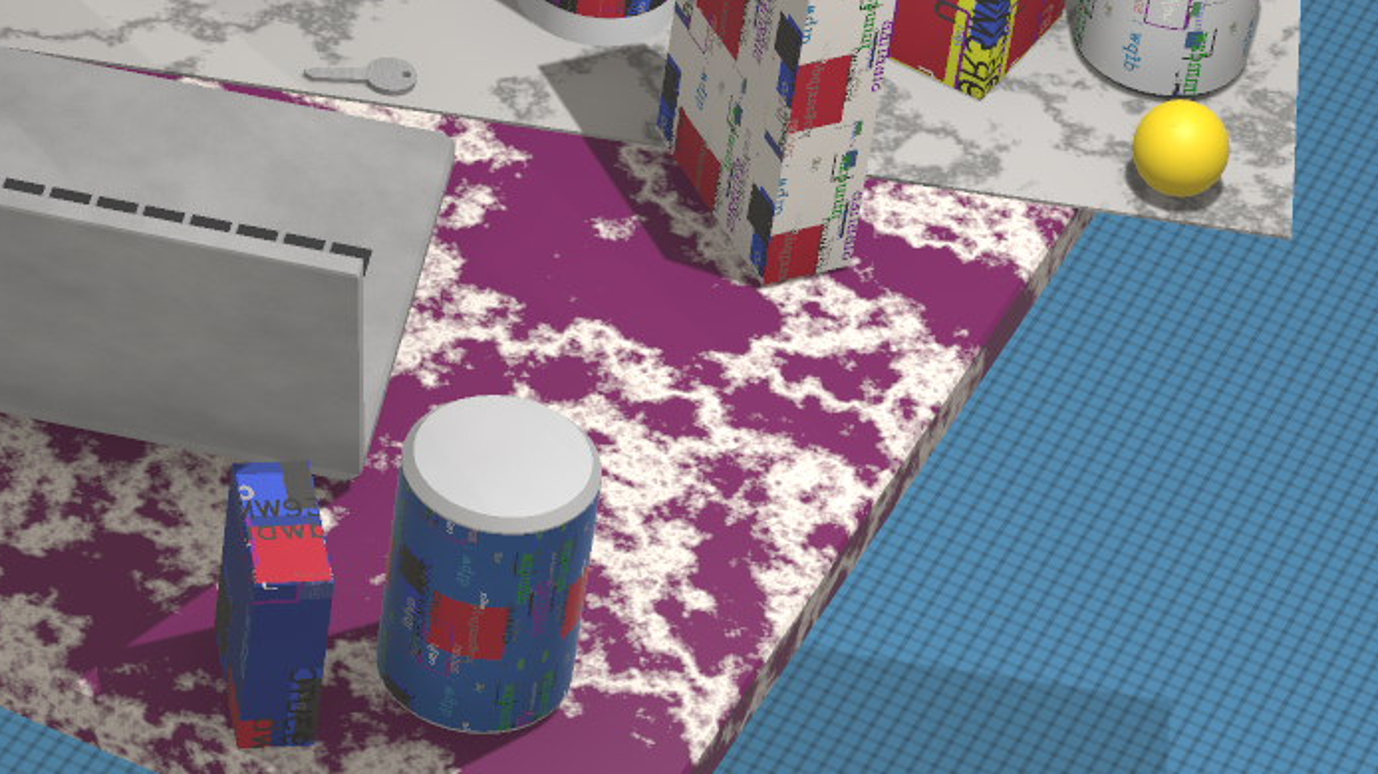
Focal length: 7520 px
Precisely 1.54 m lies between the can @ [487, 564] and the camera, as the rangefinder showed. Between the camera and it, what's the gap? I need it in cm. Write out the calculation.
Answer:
Distance from the camera ≈ 154.0 cm (given)
No estimate is needed, so the answer is 154.0 cm.
